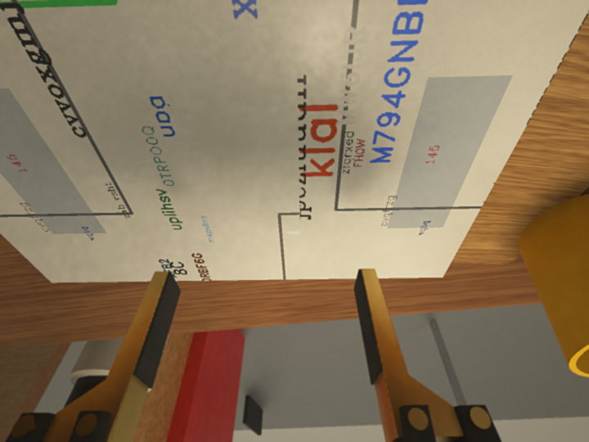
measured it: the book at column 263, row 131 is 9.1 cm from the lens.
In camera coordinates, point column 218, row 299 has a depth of 19.9 cm.
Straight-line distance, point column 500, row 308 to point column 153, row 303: 167.2 cm.
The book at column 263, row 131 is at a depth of 9.1 cm.
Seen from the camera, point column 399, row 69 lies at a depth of 7.9 cm.
